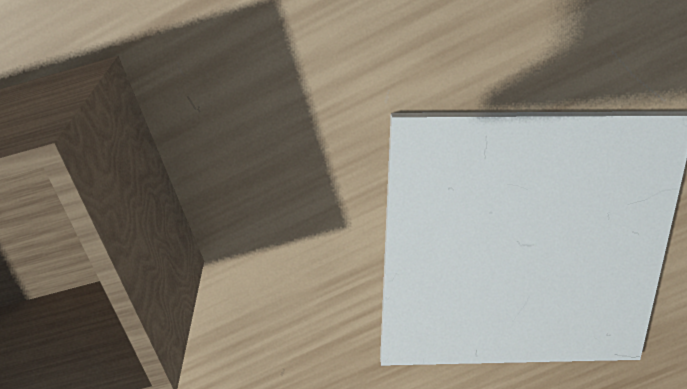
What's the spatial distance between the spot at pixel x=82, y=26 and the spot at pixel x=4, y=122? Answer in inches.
Around 1.6 inches
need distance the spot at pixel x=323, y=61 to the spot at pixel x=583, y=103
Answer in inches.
Around 3 inches
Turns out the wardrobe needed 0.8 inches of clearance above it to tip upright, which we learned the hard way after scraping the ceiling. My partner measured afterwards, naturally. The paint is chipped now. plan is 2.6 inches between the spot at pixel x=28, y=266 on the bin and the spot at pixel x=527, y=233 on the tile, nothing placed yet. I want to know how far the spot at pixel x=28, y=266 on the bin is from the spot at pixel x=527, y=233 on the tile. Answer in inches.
Around 6 inches
